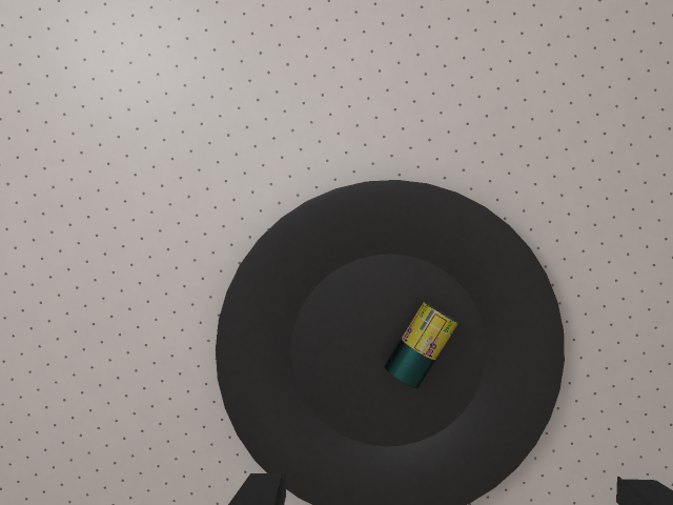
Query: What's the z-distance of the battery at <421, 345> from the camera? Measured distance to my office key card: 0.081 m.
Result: 0.416 m.
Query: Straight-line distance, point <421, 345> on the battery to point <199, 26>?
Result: 0.25 m.
